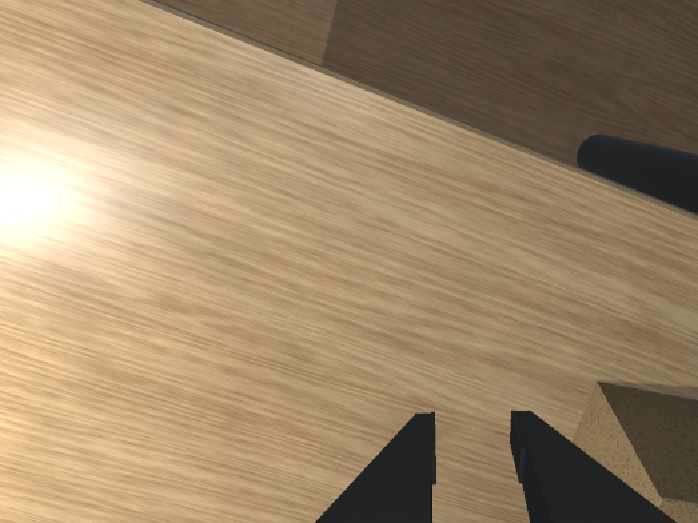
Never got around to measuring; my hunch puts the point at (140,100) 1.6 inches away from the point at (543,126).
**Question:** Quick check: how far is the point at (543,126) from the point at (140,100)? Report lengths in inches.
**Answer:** 33.3 inches.

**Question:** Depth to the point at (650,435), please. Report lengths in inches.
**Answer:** 6.8 inches.

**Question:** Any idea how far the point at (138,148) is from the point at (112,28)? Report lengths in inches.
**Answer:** 1.9 inches.

